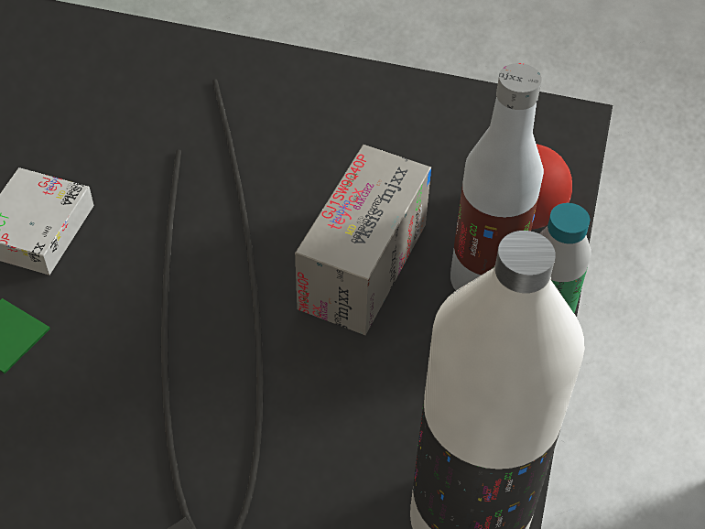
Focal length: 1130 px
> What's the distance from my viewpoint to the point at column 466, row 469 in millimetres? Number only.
697
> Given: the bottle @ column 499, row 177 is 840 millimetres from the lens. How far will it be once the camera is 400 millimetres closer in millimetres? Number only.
440
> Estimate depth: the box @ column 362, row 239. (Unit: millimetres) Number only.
899
